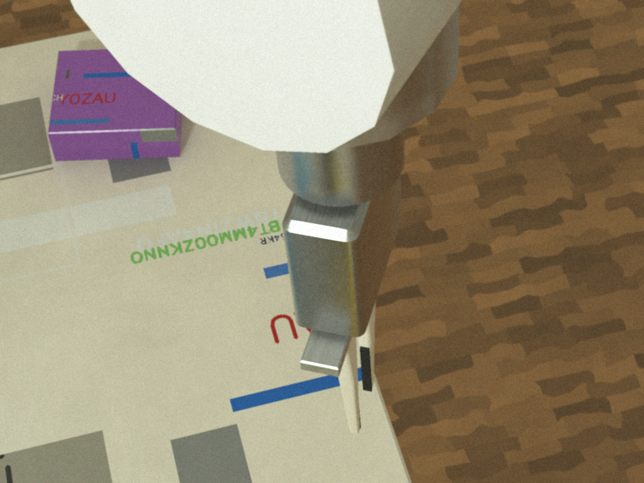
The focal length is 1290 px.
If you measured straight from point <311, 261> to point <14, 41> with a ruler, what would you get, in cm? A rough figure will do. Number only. 191
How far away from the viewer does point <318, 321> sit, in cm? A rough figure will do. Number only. 49
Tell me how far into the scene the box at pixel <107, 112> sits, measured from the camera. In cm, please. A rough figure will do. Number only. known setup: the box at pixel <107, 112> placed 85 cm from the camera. 85
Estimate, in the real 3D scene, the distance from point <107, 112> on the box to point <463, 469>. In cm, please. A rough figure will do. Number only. 103
